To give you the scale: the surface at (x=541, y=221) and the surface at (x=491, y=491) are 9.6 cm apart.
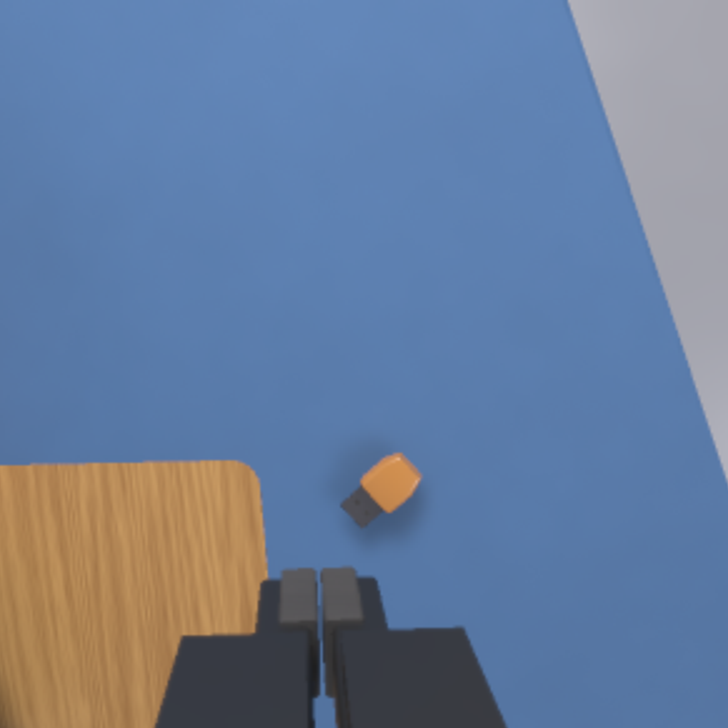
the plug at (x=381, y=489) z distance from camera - 25.1 cm
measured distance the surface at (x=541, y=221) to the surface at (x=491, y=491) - 9.6 cm
